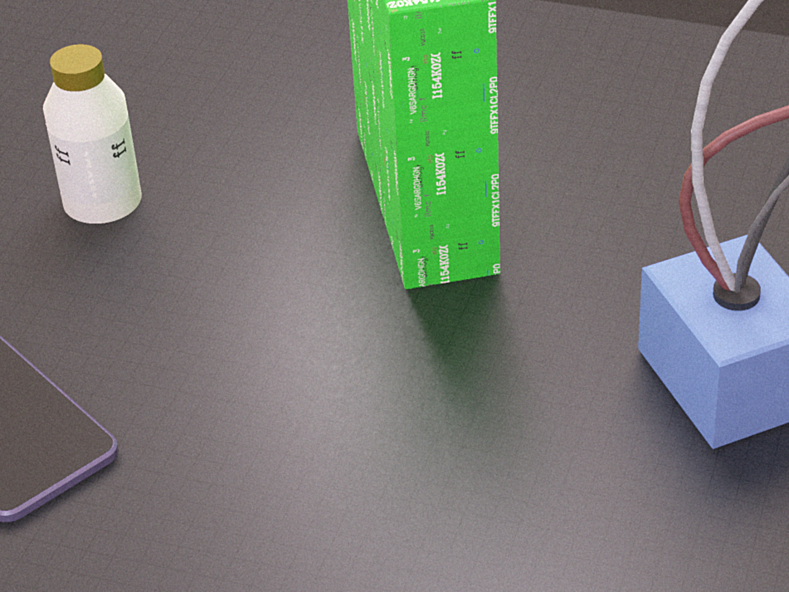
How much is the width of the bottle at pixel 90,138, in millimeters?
48 mm

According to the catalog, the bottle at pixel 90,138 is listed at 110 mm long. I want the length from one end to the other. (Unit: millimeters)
110 mm

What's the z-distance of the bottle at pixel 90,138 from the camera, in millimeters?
1114 mm

